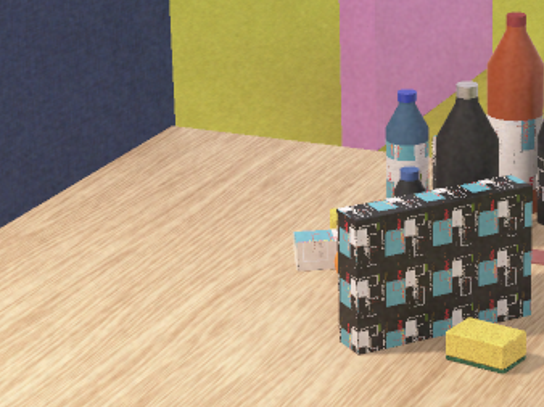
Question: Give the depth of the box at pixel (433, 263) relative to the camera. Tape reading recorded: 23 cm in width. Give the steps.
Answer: Actual span = 23.0 cm (given)
Endpoints: (422, 192), (448, 329)
Span in the image = sqrt((448 - 422)^2 + (329 - 192)^2) = 139 px
Focal length ≈ 2110 px
Distance from the camera = focal length * actual span / span in the image = 2110 * 23.0 / 139 = 349.1 cm
